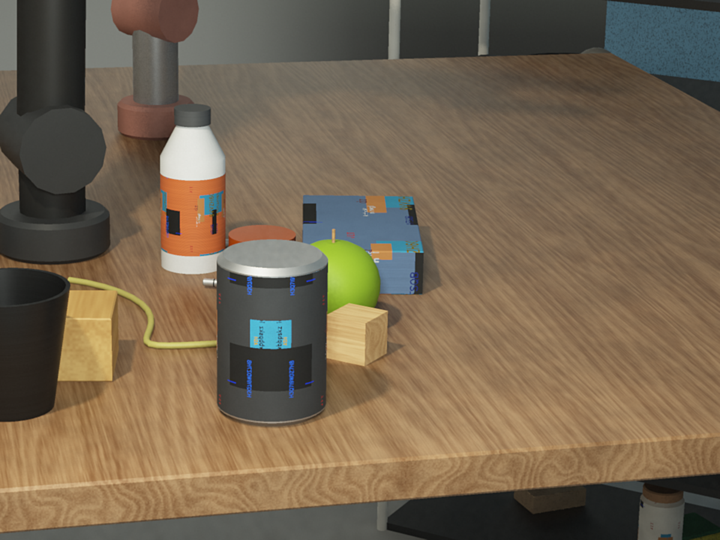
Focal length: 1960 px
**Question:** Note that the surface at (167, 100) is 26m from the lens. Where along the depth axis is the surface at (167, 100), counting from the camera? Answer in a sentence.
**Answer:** 26m can't be right. It looks like about 2.06m.

